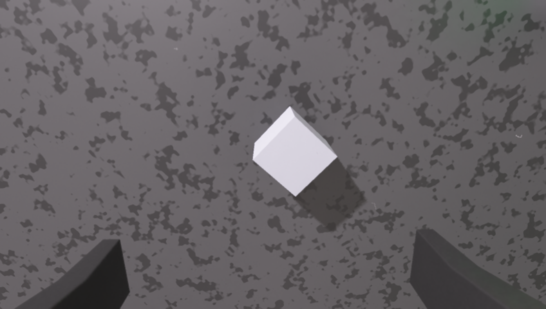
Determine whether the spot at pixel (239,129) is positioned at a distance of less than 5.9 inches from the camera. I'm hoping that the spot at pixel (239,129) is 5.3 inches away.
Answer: nope
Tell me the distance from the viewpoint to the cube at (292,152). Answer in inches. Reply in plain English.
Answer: The cube at (292,152) is at a depth of 6.1 inches.
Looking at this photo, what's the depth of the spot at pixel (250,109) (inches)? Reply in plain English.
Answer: Seen from the camera, the spot at pixel (250,109) lies at a depth of 7.1 inches.
